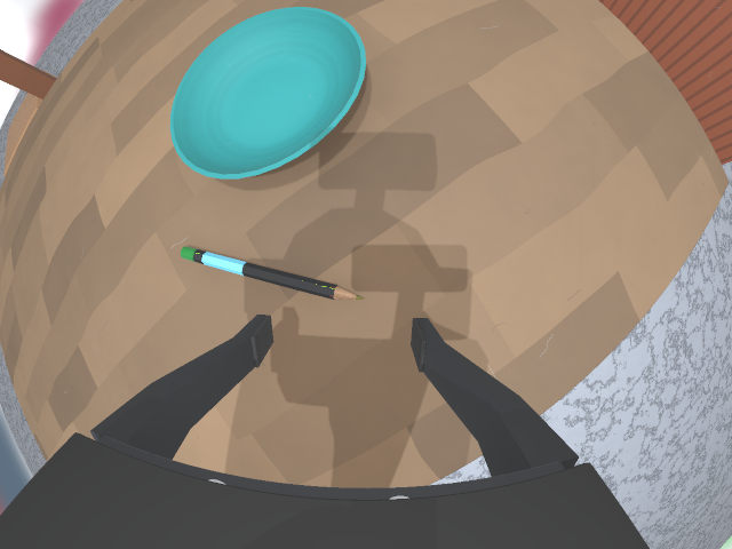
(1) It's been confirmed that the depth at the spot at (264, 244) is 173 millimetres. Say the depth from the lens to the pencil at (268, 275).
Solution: The camera is separated from the pencil at (268, 275) by 164 millimetres.
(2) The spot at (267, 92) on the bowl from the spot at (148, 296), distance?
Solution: The straight-line distance between the spot at (267, 92) on the bowl and the spot at (148, 296) is 171 millimetres.
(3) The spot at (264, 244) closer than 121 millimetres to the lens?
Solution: nope
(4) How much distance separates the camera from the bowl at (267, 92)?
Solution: The distance between the lens and the bowl at (267, 92) is 170 millimetres.
